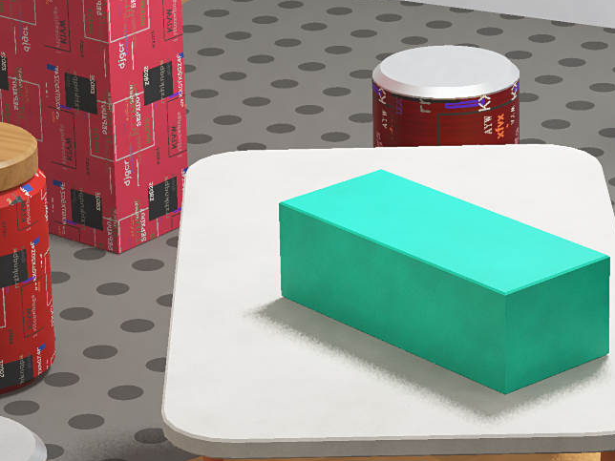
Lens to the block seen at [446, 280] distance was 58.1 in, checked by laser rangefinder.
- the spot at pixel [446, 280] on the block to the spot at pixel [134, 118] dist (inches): 25.3
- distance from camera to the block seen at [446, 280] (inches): 58.1
